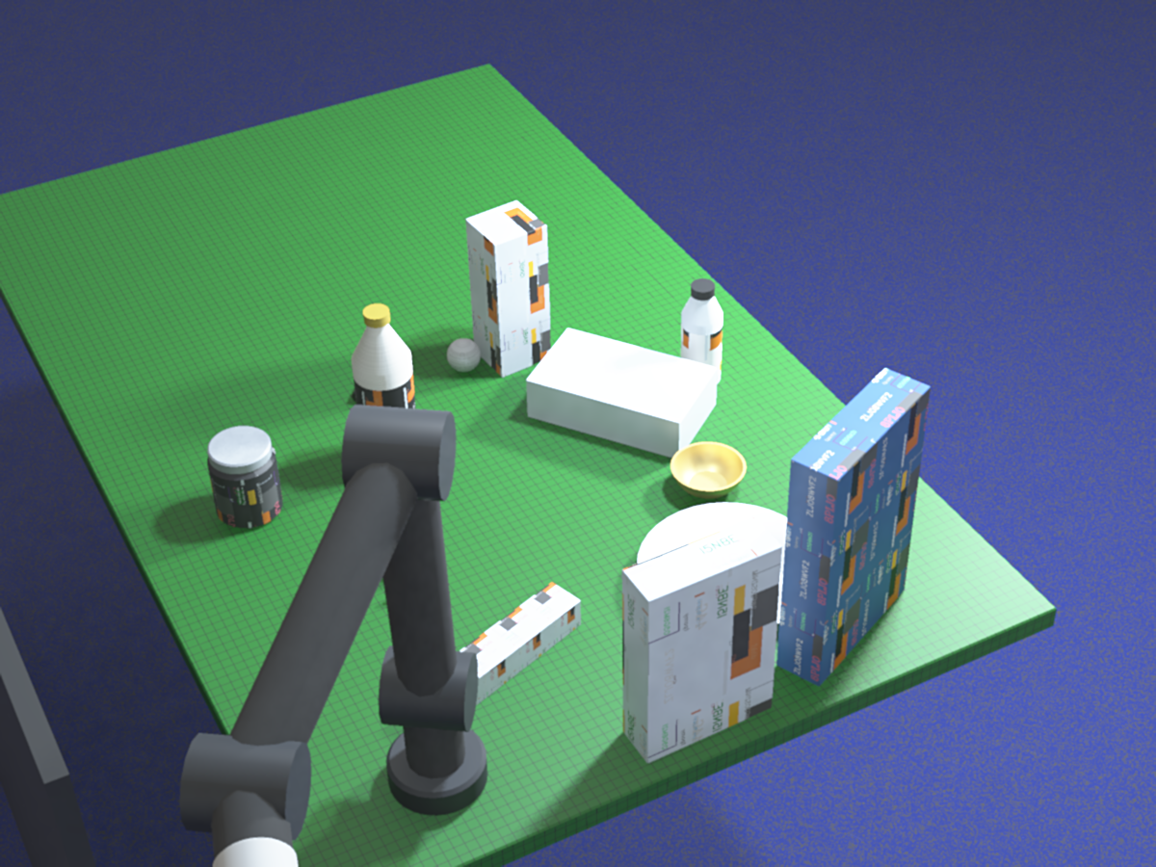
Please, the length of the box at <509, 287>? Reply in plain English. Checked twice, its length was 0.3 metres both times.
It's 0.3 metres long.

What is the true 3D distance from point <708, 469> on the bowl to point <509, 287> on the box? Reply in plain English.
I get 0.47 metres.

